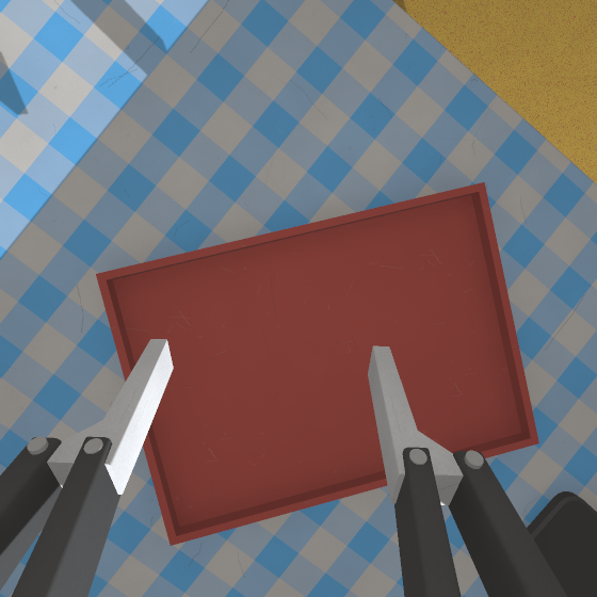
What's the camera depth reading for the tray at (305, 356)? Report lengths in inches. 8.5
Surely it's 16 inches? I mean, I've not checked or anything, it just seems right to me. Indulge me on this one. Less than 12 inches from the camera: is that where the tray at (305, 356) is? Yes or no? Yes
